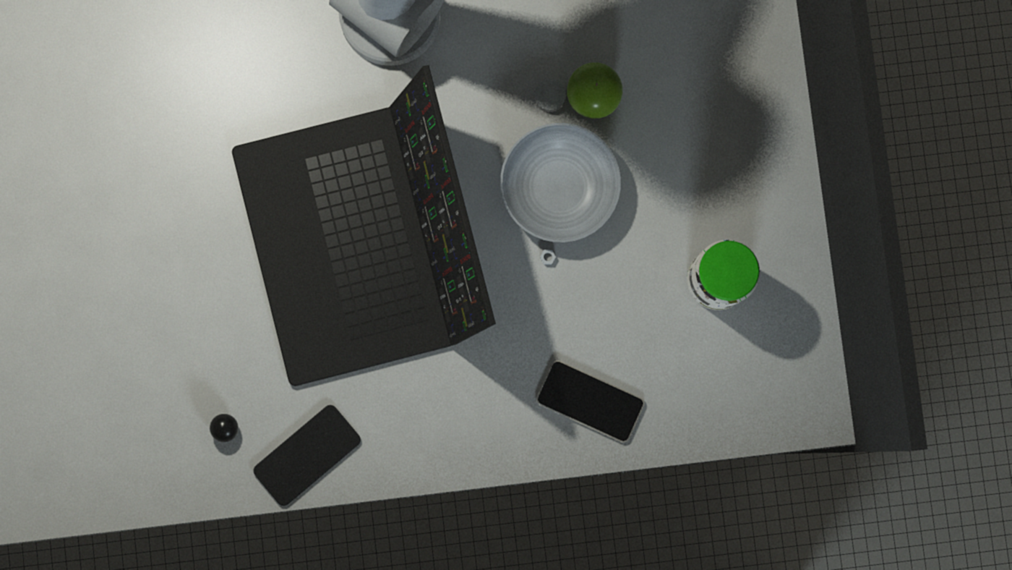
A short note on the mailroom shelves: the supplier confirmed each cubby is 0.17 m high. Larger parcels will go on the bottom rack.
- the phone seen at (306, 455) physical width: 0.07 m
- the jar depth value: 2.47 m
